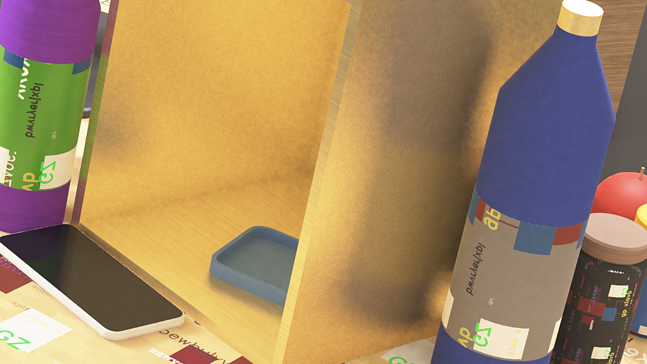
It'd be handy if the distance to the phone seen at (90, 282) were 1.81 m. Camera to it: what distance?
2.05 m
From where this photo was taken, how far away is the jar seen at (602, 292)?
2.05 m
